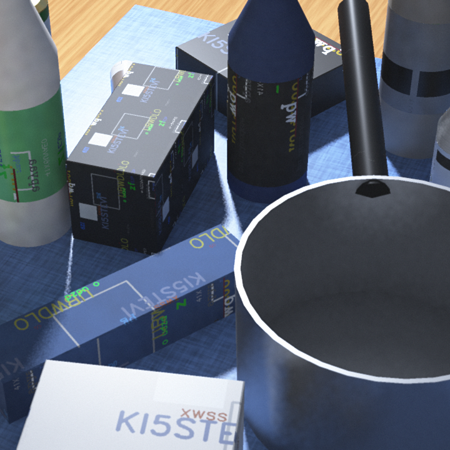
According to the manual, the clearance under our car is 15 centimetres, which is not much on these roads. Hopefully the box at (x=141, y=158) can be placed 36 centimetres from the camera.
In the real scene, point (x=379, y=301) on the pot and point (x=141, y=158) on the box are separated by 18.1 centimetres, point to point.
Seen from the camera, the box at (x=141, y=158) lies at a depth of 80.5 centimetres.
